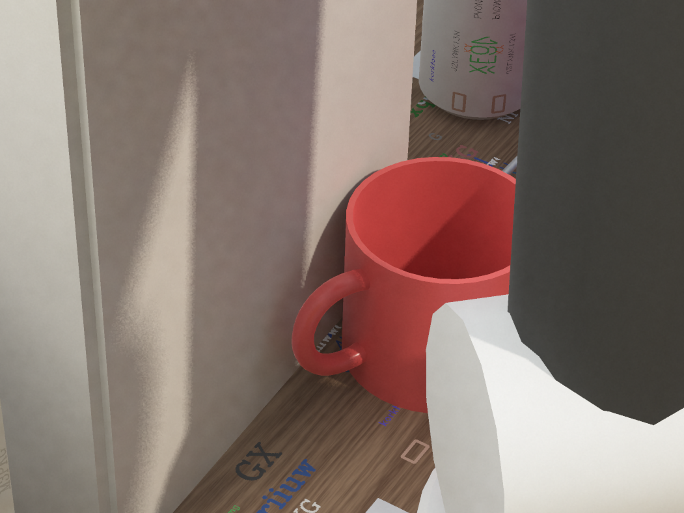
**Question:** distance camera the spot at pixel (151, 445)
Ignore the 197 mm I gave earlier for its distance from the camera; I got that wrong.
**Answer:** 782 mm

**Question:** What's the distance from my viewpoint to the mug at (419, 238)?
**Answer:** 917 mm

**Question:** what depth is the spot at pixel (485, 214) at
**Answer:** 900 mm

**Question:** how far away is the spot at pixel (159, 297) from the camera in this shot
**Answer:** 741 mm

